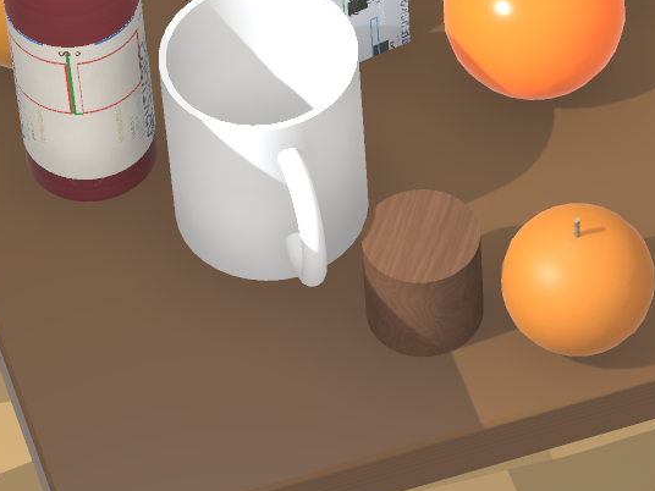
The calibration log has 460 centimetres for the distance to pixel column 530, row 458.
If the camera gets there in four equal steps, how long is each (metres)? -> It works out to 1.15 meters.
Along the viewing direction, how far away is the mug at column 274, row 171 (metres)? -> The distance from the camera to the mug at column 274, row 171 is 3.1 meters.
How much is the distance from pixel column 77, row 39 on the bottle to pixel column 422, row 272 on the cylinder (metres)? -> The straight-line distance between pixel column 77, row 39 on the bottle and pixel column 422, row 272 on the cylinder is 0.23 meters.
